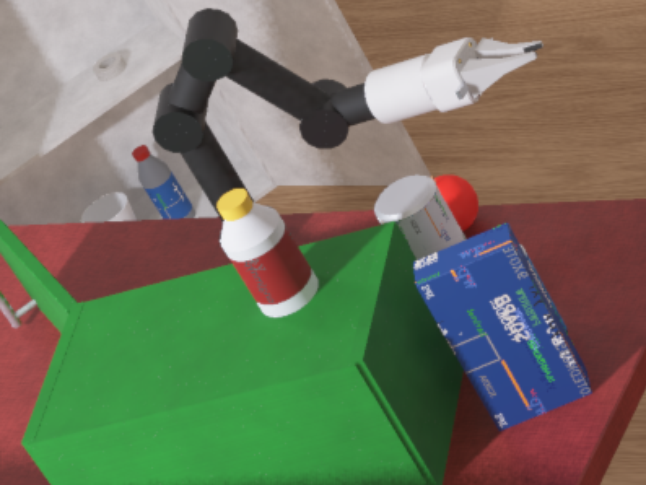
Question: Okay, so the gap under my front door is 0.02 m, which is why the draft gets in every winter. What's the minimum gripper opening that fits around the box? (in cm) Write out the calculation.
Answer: Distance ≈ 233.7 cm
Edge pixels: (456, 352), (549, 302)
Span in pixels = √((549 − 456)² + (352 − 302)²) = 106 px
Focal length ≈ 2600 px
Physical span = distance × span in pixels ÷ focal length = 233.7 × 106 ÷ 2600 = 9.5 cm
